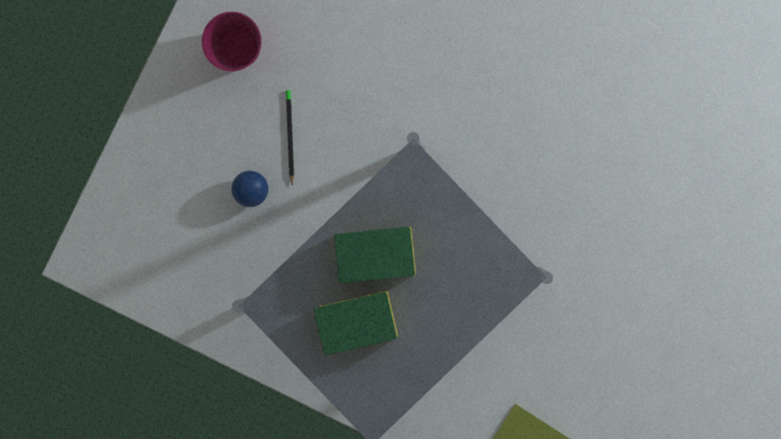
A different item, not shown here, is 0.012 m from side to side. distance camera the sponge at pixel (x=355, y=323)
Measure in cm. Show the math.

Real size ≈ 6.7 cm
Opposite edges: (350, 299), (361, 347)
Apparent size = √((361 − 350)² + (347 − 299)²) = 49 px
Focal length ≈ 1710 px
Depth = focal length × real size ÷ apparent size = 1710 × 6.7 ÷ 49 = 233.8 cm
